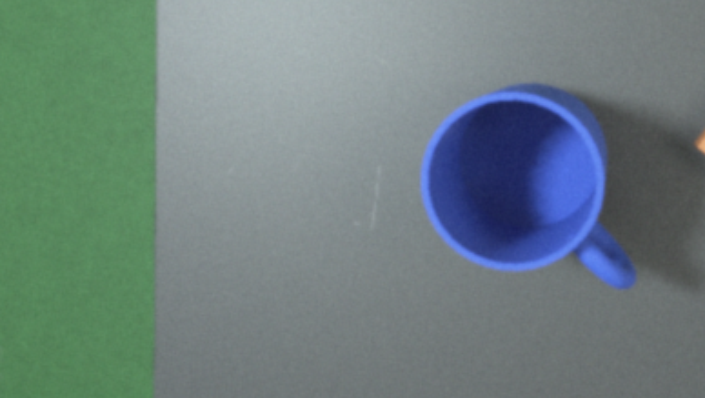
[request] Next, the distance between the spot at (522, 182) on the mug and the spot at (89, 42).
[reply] 109.1 centimetres
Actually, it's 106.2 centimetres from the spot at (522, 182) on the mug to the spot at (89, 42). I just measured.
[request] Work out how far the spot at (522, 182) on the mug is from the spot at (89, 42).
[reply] 106.2 centimetres
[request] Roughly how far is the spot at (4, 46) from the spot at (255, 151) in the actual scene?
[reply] 106.7 centimetres
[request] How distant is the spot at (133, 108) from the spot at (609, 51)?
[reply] 103.7 centimetres
